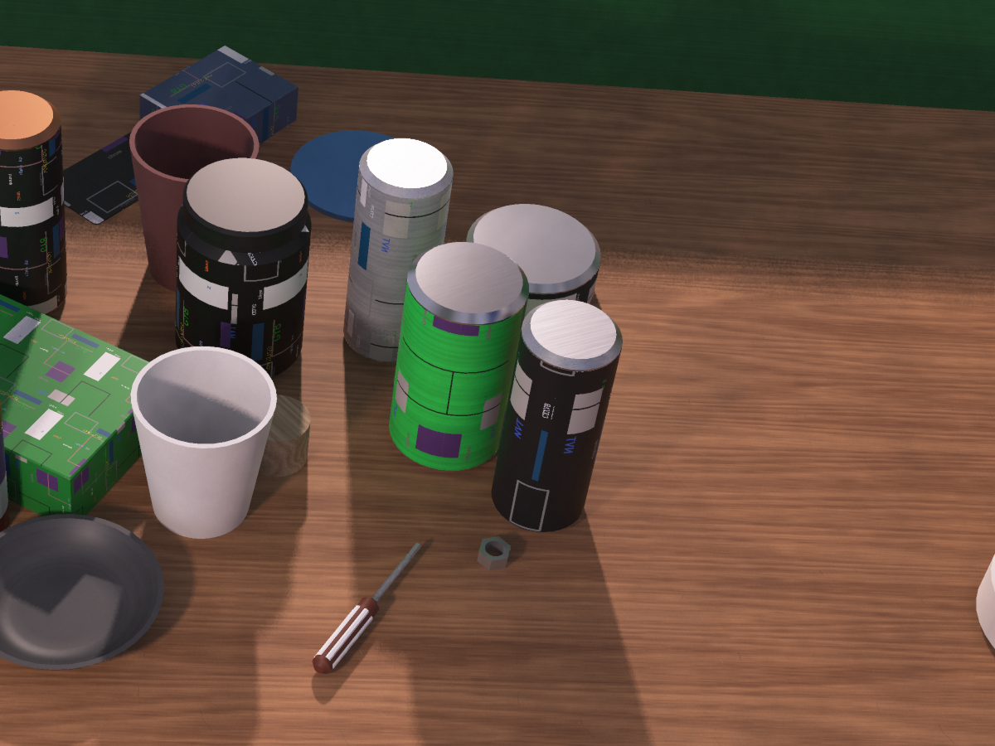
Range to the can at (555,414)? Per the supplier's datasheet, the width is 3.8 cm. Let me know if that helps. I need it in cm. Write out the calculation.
Actual size ≈ 3.8 cm (as stated)
Edges: (506, 406), (603, 426)
Apparent size = sqrt((603 - 506)^2 + (426 - 406)^2) = 99 px
Focal length ≈ 1900 px
Distance from the camera = focal length * actual size / apparent size = 1900 * 3.8 / 99 = 72.9 cm
